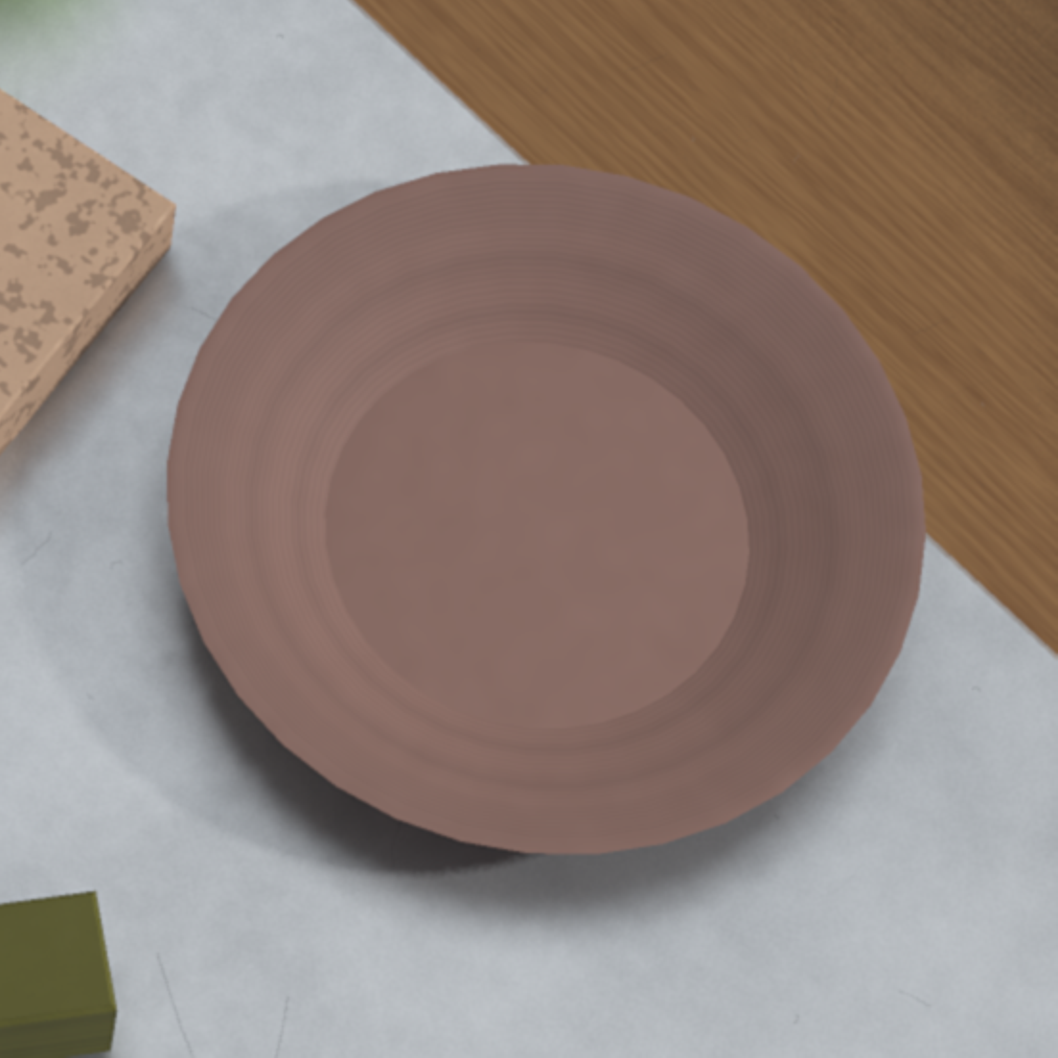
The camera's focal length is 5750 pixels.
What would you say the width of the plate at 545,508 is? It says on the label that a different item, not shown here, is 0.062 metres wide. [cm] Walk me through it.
Distance ≈ 130.1 cm
Edge pixels: (167, 509), (922, 509)
Apparent span = 922 - 167 = 755 px
Real span = distance · apparent span / focal length = 130.1 · 755 / 5750 = 17.1 cm
